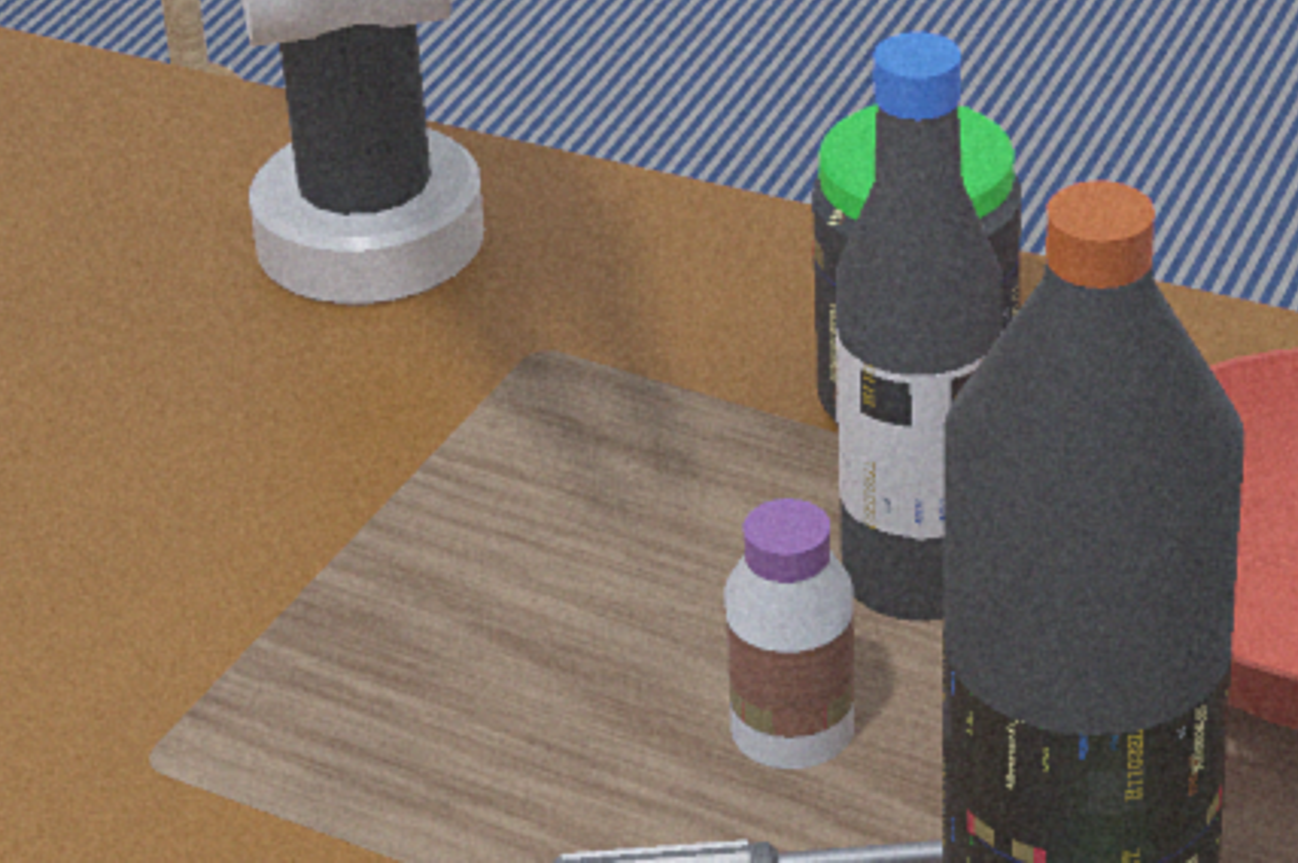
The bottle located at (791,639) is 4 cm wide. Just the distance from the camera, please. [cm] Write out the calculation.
Real size: about 4.0 cm (your figure)
Opposite edges: (728, 633), (852, 633)
Size in the image = 852 - 728 = 124 px
Focal length: about 3370 px
Distance from the camera = focal length * real size / size in the image = 3370 * 4.0 / 124 = 108.7 cm
